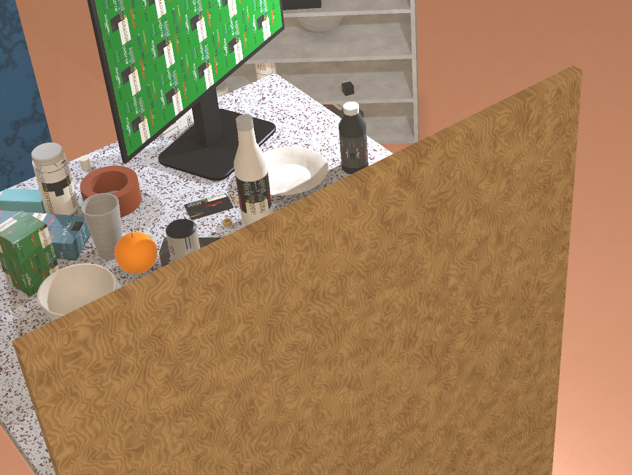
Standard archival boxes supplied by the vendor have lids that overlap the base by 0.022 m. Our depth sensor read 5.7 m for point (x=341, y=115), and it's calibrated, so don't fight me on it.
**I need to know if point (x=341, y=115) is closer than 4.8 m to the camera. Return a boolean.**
False

